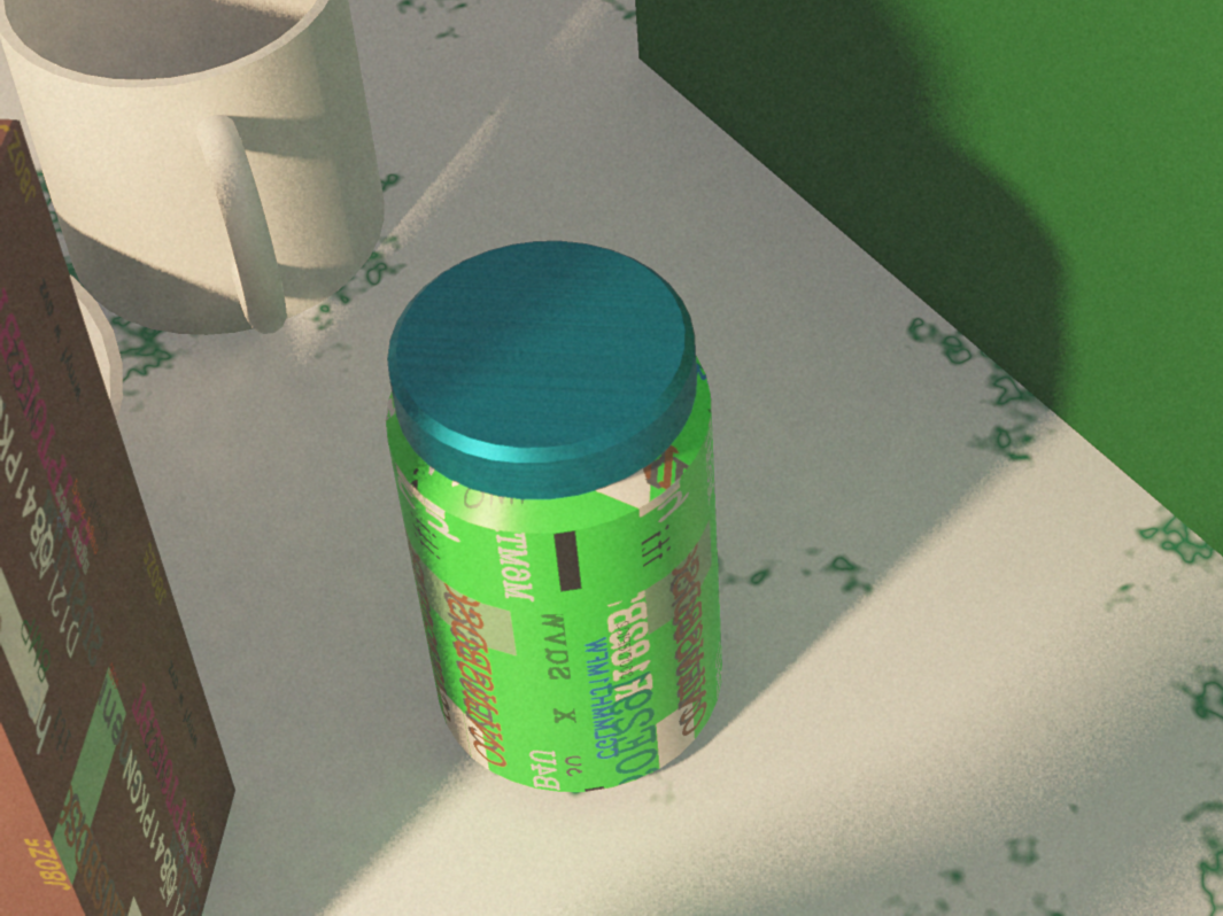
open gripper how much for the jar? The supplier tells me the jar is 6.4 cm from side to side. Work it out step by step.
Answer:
Real size = 6.4 cm (as stated)
Answer: 6.4 cm
